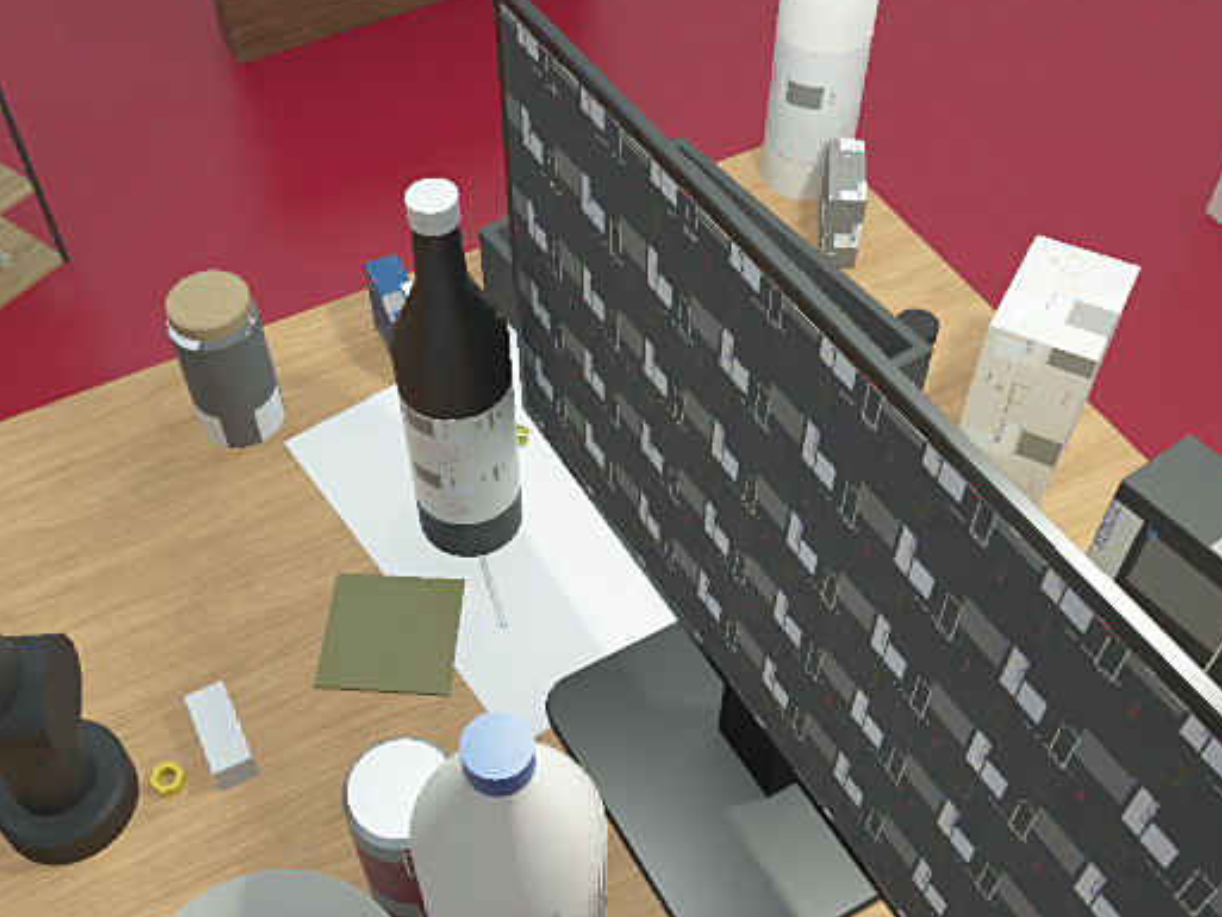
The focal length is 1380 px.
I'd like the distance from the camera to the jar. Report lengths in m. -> 0.984
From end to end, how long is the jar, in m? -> 0.14
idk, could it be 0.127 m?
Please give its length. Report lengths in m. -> 0.14
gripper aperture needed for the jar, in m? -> 0.062
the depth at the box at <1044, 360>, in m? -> 0.869
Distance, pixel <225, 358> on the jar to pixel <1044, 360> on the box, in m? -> 0.552
